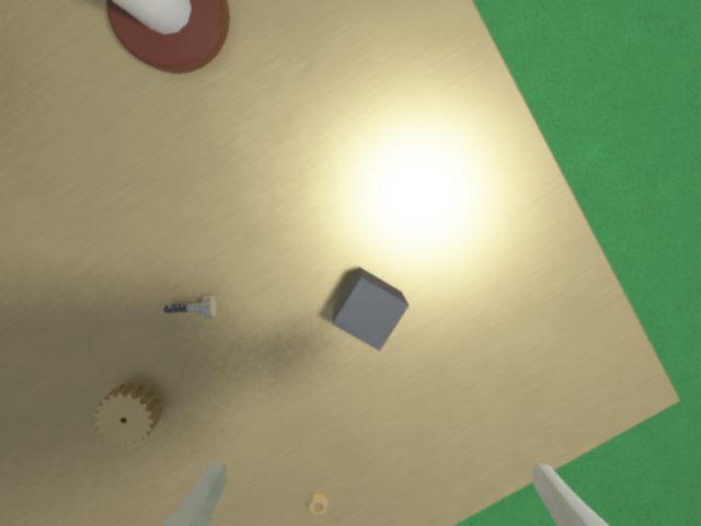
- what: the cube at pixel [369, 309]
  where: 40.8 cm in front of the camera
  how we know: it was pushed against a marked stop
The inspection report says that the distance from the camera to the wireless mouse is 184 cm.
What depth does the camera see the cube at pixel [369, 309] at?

40.8 cm

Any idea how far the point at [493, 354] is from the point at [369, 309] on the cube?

approx. 15.7 cm

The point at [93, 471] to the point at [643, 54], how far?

approx. 154.8 cm

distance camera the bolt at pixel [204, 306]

approx. 43.5 cm

